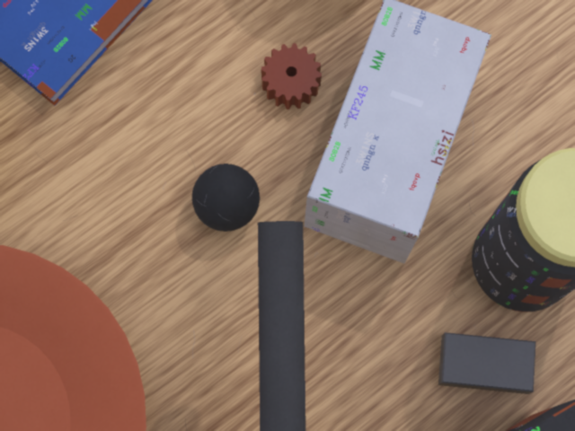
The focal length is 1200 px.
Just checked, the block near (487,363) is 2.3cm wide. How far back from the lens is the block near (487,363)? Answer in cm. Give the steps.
Real span = 2.3 cm, as given
Edge pixels: (484, 388), (490, 337)
Span in pixels = √((490 − 484)² + (388 − 337)²) = 51 px
Depth = focal length × real span / span in pixels = 1200 × 2.3 / 51 = 54.1 cm
